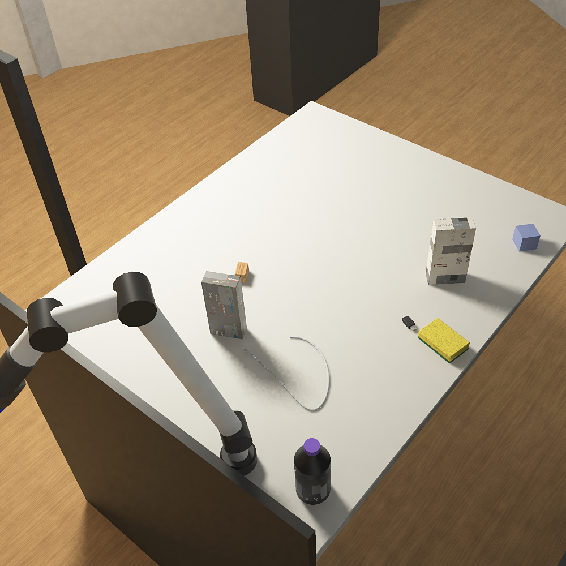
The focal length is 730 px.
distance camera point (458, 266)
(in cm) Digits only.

176.1

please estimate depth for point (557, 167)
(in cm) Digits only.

352.8

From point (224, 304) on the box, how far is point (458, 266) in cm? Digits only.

57.5

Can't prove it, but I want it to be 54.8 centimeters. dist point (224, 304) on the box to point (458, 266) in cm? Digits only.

57.5

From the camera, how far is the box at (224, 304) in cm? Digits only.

163.4

